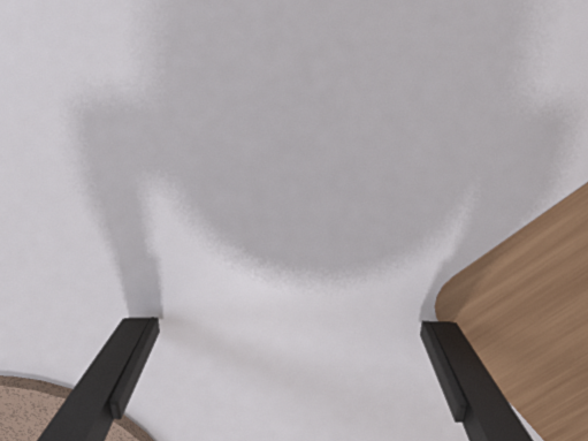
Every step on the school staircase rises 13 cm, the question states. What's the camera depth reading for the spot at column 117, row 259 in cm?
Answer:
about 11.6 cm
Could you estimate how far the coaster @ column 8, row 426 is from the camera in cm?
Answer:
about 13 cm
